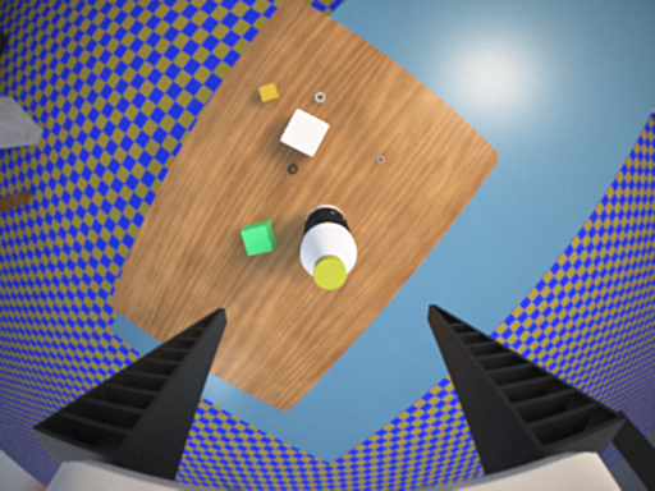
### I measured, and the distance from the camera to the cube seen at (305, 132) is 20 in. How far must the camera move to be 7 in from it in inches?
13 in

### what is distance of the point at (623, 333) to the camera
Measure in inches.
74 in

